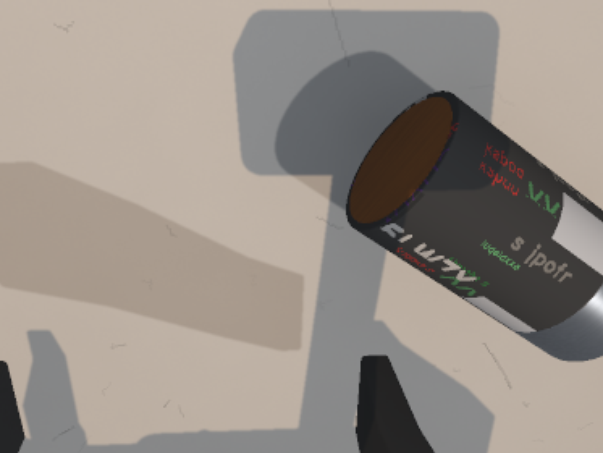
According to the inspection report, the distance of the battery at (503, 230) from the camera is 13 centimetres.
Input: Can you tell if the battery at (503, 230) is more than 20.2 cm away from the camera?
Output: no
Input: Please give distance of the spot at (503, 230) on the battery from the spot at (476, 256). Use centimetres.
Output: 0.7
